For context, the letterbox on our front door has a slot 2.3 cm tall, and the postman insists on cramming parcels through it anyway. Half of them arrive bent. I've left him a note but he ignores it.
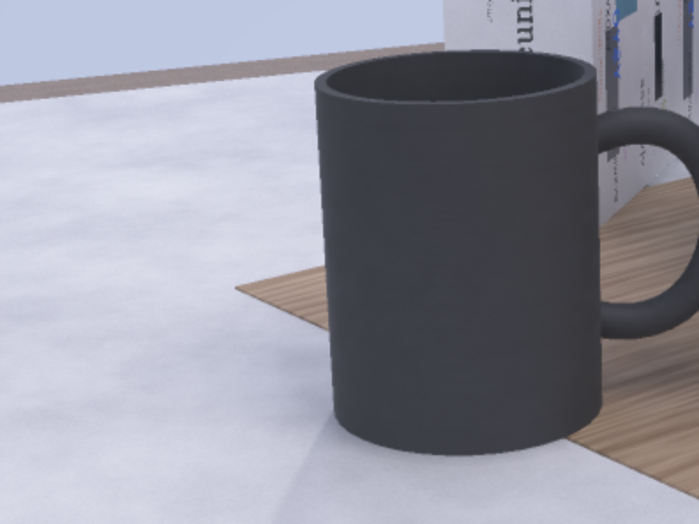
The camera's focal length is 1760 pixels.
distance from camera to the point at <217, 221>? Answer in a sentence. The camera sees the point at <217, 221> at a depth of 68.1 cm.
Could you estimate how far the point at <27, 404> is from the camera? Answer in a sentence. The z-distance from the camera to the point at <27, 404> is 50.2 cm.
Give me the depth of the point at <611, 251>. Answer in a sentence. The depth of the point at <611, 251> is 61.1 cm.
